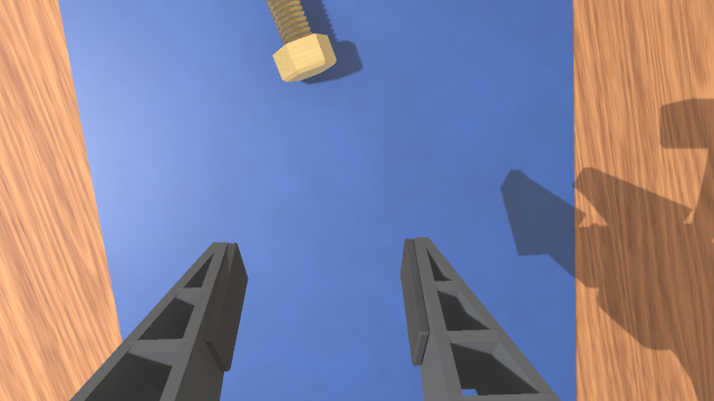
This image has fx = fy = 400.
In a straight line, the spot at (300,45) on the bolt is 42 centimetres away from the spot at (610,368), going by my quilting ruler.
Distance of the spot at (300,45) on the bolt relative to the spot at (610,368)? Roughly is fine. 42 centimetres.
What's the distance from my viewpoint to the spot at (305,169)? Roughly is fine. 33 centimetres.
